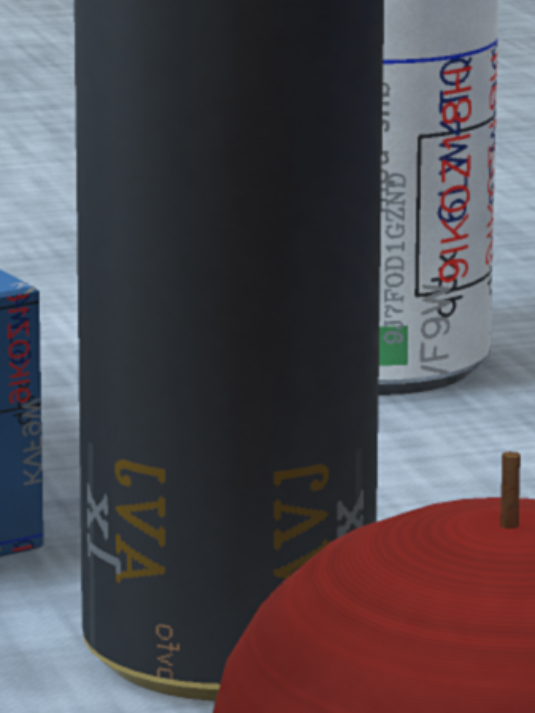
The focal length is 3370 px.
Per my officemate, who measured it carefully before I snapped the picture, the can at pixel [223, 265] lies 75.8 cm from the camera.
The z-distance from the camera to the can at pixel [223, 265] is 75.8 cm.
